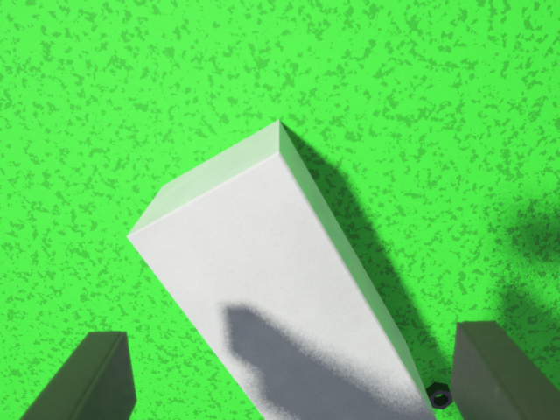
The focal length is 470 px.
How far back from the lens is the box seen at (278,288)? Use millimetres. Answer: 178mm.
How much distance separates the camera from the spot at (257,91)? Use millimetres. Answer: 210mm.
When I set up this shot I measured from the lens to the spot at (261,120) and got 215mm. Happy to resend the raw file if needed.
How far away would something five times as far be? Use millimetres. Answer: 1075mm.
